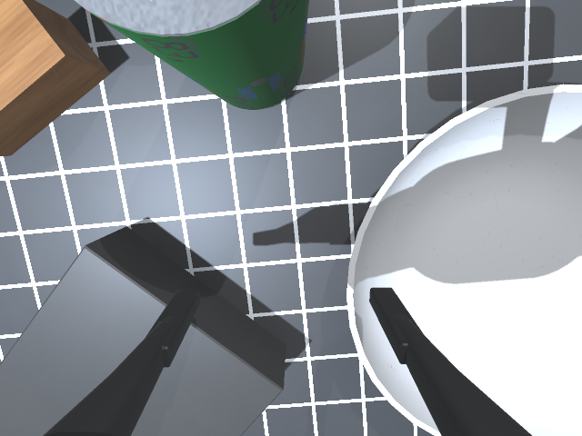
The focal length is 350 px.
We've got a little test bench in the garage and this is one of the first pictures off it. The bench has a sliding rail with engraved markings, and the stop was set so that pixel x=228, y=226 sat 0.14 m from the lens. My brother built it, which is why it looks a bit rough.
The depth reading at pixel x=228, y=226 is 0.14 m.
